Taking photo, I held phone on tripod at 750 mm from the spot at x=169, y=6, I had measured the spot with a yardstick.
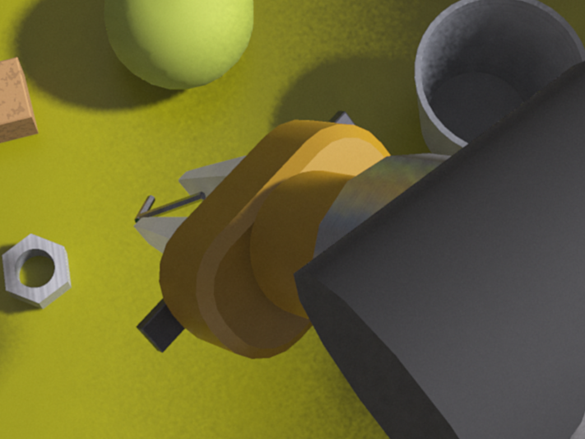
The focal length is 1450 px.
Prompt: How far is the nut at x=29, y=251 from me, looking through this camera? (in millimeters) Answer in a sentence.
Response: The depth at the nut at x=29, y=251 is 777 mm.

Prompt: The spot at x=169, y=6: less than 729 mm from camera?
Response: No

